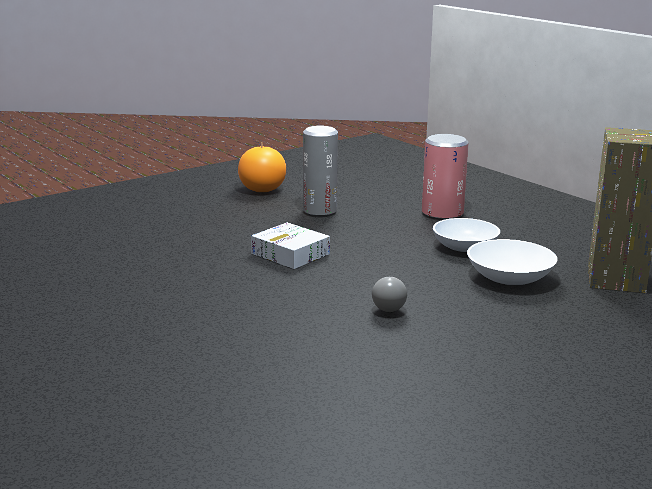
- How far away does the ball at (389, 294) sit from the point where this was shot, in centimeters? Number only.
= 109.5
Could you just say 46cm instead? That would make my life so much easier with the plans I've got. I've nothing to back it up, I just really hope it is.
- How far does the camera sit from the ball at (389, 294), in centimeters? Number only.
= 109.5
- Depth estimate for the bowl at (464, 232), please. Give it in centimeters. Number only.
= 135.3
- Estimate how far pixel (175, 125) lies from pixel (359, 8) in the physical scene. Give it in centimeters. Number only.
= 114
